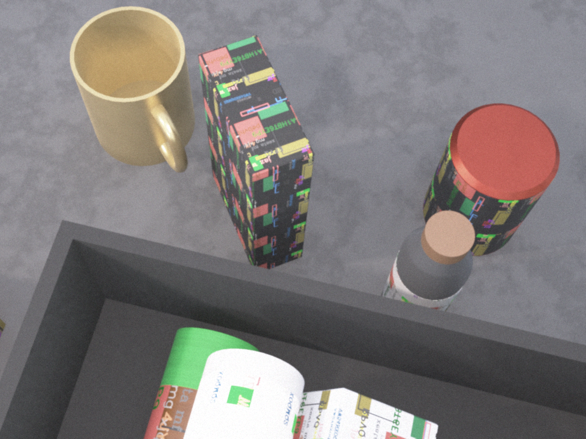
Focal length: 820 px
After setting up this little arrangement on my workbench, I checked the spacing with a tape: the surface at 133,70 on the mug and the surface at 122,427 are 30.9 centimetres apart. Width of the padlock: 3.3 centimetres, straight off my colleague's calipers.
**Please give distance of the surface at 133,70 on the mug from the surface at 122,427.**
30.9 centimetres

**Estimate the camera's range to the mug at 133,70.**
~72.7 centimetres

